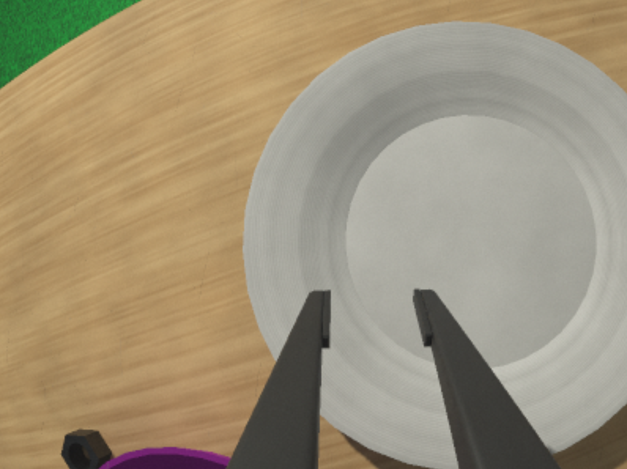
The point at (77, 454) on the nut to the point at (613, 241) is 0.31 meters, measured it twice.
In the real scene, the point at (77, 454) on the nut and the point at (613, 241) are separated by 0.31 meters, point to point.
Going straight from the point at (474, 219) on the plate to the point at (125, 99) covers 0.205 meters.
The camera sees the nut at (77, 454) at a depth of 0.231 meters.
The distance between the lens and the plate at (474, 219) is 0.204 meters.
